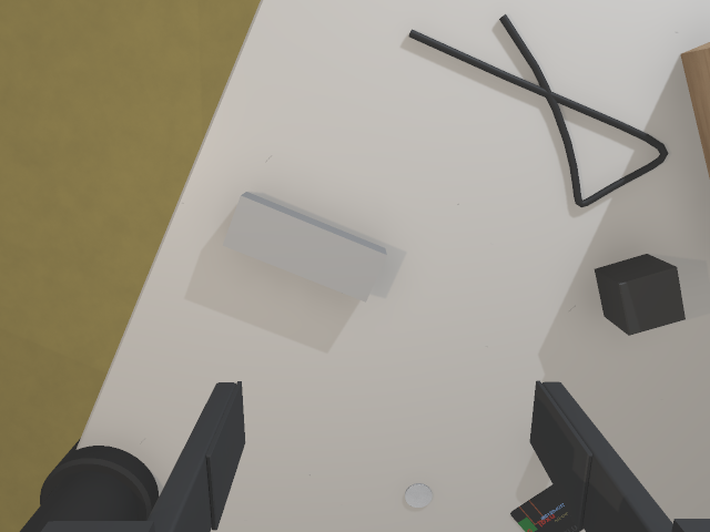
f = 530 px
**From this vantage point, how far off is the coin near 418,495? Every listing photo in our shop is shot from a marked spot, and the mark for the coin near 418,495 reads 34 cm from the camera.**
34 cm

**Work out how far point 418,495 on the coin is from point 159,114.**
Around 79.6 cm

